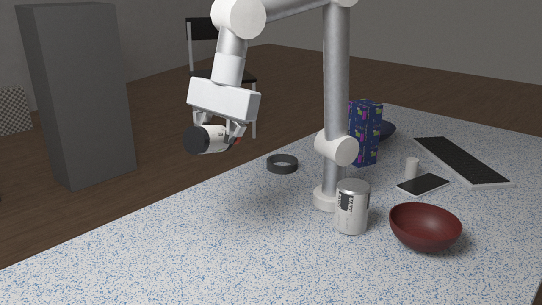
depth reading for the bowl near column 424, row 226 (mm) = 919
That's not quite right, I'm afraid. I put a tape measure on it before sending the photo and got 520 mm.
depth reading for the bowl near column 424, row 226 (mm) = 520
